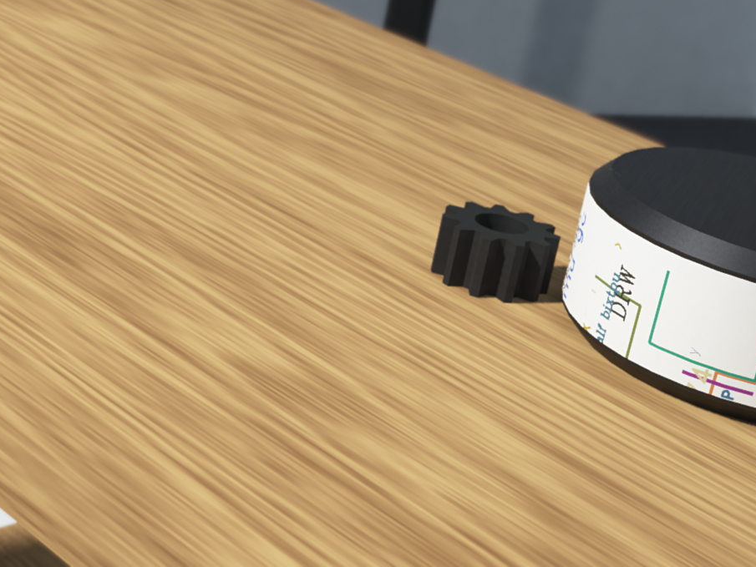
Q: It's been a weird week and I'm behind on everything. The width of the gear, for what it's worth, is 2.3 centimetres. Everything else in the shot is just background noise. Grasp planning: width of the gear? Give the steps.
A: Actual size ≈ 2.3 cm (as stated)
So the width is 2.3 cm.
